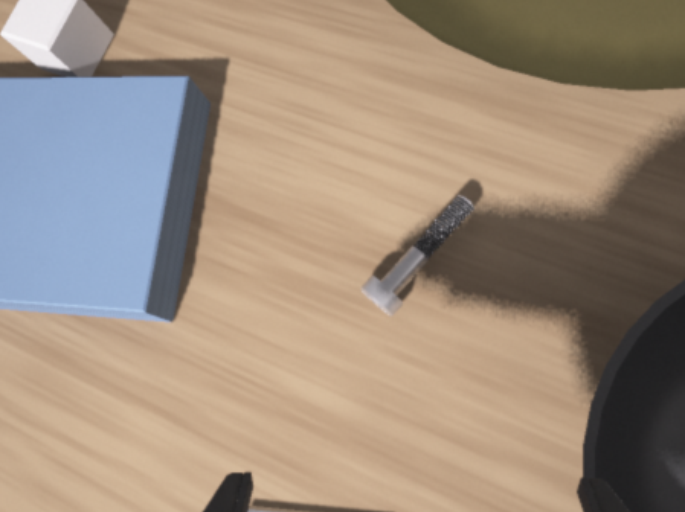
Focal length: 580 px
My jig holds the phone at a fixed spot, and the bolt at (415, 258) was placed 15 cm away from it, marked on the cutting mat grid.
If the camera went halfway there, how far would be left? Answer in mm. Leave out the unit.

75

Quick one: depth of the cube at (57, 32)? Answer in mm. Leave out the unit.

183

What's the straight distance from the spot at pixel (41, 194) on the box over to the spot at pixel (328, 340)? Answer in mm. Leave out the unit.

93

